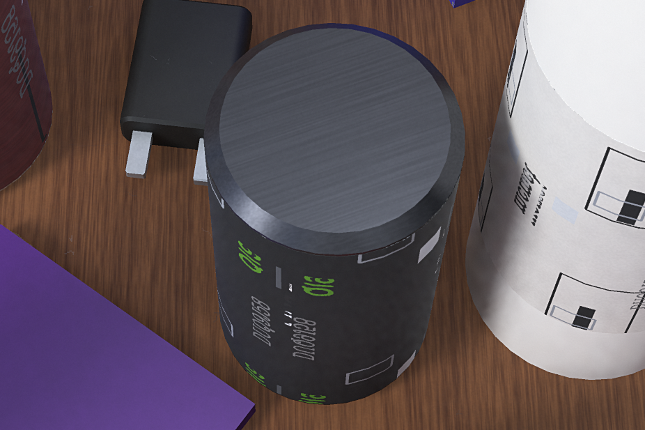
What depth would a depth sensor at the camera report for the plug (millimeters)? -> 542
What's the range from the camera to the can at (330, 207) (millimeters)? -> 405
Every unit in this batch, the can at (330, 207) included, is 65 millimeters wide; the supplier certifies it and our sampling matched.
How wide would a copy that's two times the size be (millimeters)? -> 130
